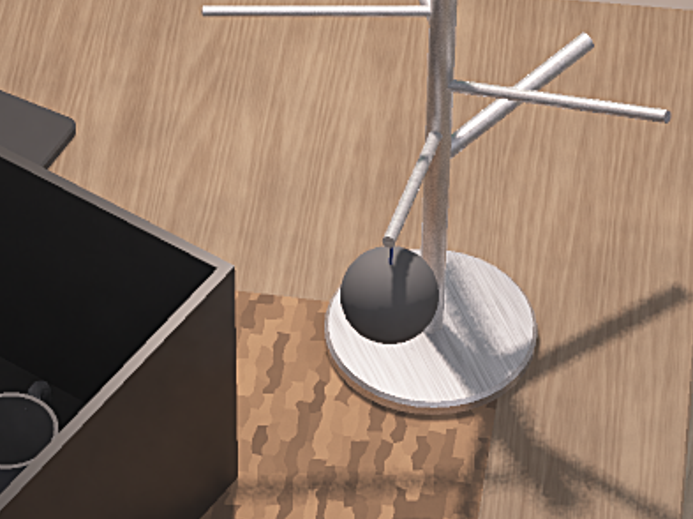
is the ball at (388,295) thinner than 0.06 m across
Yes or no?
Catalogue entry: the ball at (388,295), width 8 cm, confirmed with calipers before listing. no
